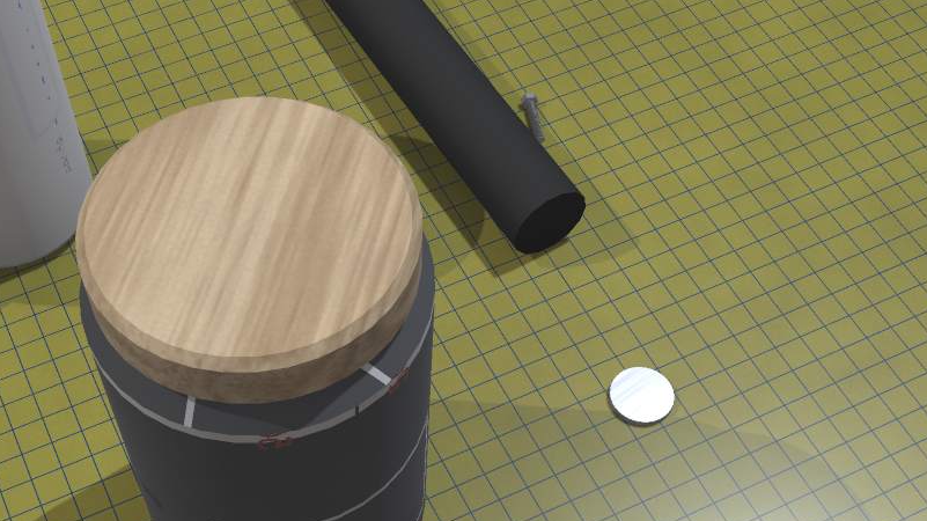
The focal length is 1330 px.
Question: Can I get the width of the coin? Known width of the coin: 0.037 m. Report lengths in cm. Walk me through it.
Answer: Physical size ≈ 3.7 cm, as given
There's nothing to calculate: the width is 3.7 cm.
